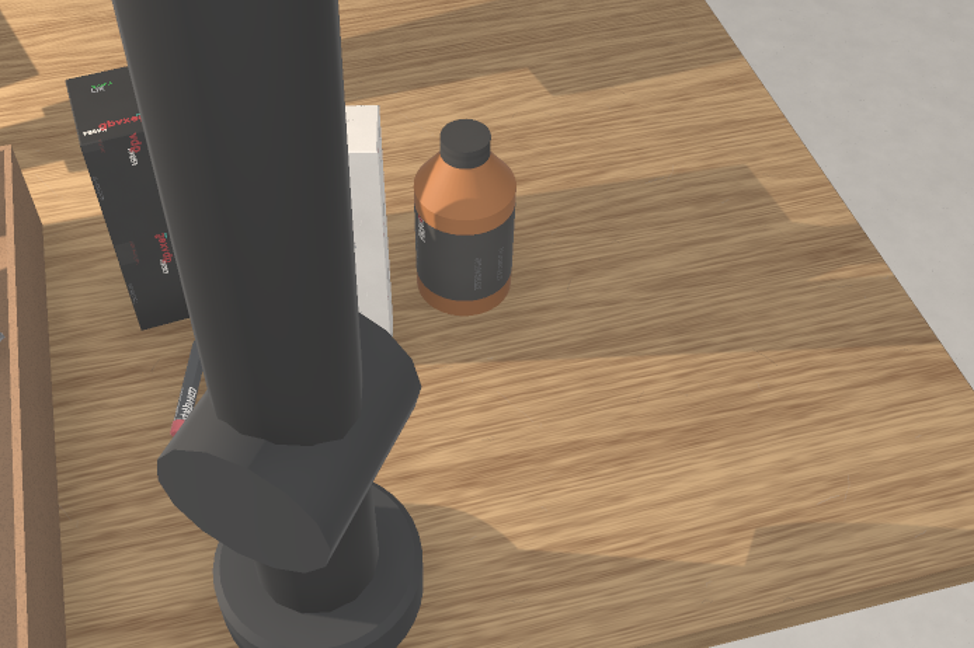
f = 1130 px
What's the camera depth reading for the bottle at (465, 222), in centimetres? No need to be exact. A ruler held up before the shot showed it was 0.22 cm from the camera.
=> I think there's been a mix-up: it looks like 68 cm, not 0.22 cm.
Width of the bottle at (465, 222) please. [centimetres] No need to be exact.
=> 6 cm
